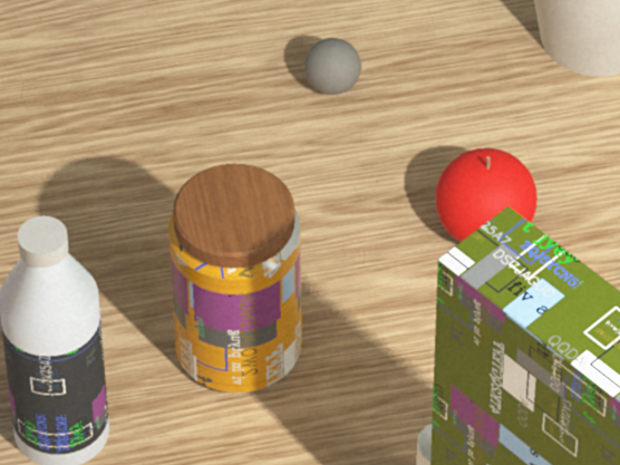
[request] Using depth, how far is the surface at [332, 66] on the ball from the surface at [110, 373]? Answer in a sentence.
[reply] They're about 0.28 metres apart.
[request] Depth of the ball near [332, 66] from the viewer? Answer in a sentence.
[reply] I'd say 2.44 metres.
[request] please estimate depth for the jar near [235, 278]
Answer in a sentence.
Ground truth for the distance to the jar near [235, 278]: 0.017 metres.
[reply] That 0.017 metres doesn't fit this picture. I'd estimate 2.21 metres.
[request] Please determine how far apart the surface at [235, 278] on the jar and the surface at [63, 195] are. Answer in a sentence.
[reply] That's roughly 0.25 metres.
